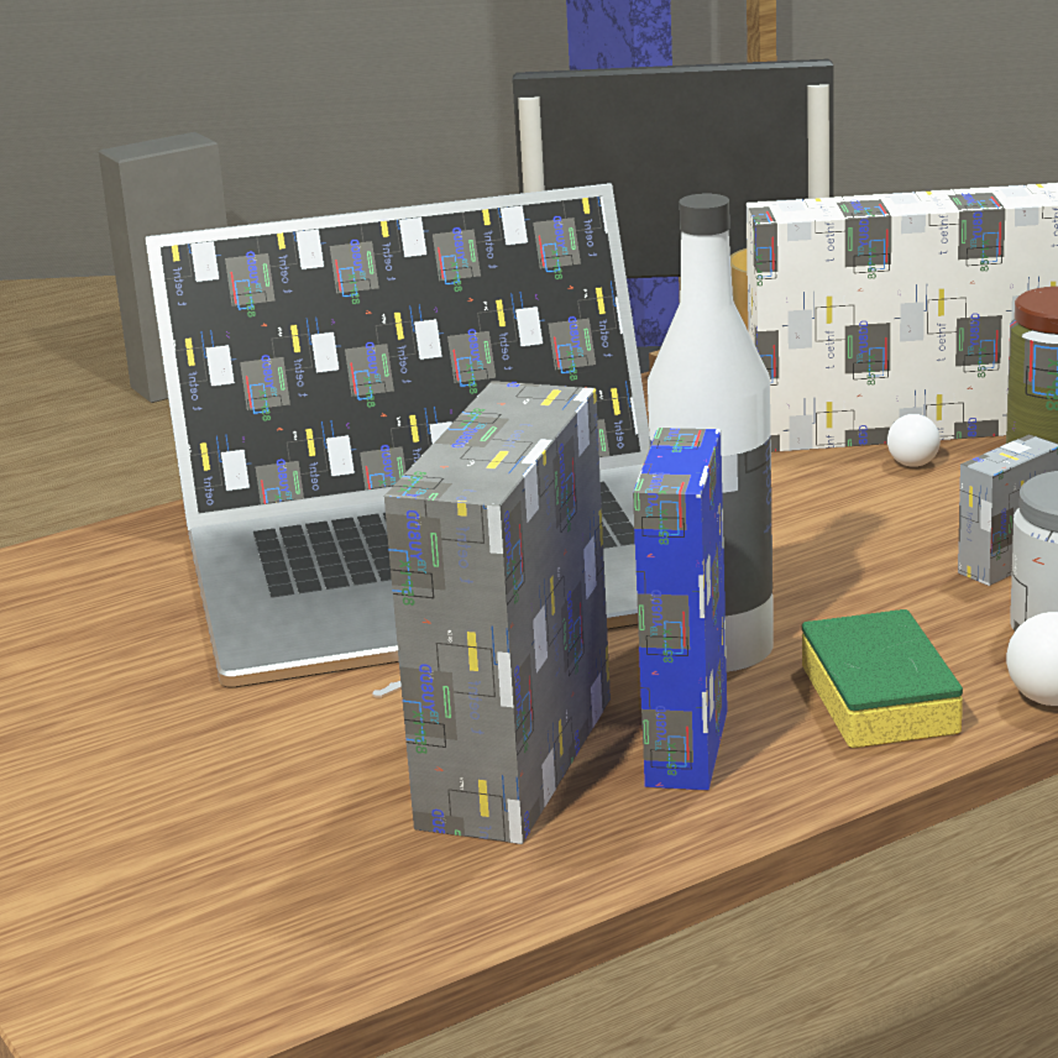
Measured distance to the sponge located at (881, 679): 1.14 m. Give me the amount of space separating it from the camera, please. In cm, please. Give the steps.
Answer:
Distance = 114.0 cm (given)
So the depth is 114.0 cm.
